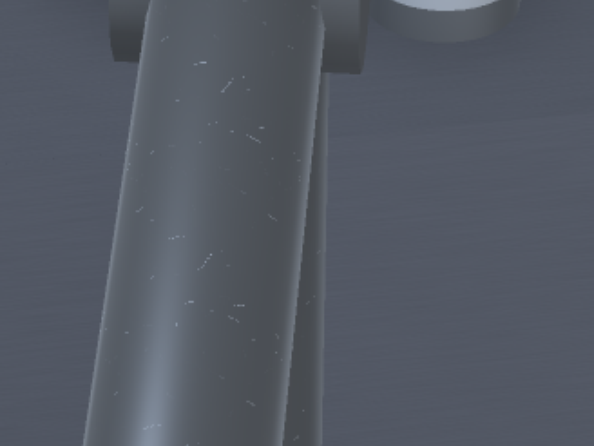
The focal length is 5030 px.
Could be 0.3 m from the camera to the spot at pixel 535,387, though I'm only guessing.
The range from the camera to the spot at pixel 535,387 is 2 m.
